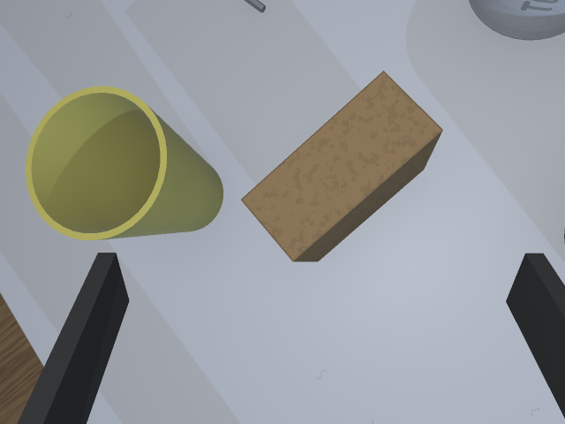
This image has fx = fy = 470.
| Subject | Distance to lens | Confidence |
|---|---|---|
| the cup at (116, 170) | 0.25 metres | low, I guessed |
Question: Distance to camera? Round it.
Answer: About 0.27 metres.

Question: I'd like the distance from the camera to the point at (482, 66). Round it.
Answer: About 0.28 metres.

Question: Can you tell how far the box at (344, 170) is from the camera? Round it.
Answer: About 0.2 metres.

